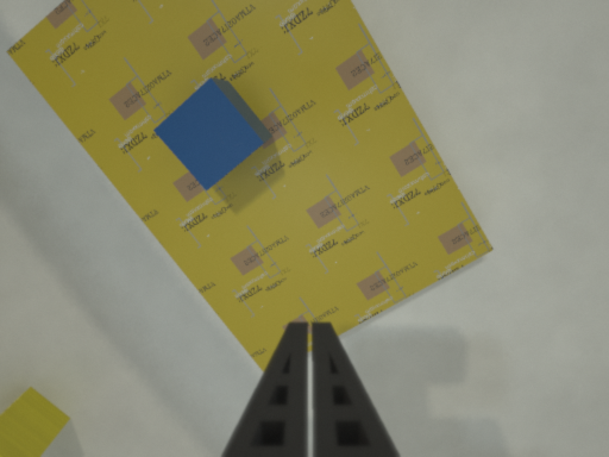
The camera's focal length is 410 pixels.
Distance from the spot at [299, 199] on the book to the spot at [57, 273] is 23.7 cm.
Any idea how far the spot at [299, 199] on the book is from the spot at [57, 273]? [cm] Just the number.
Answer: 23.7
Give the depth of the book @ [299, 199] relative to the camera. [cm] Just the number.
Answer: 30.4
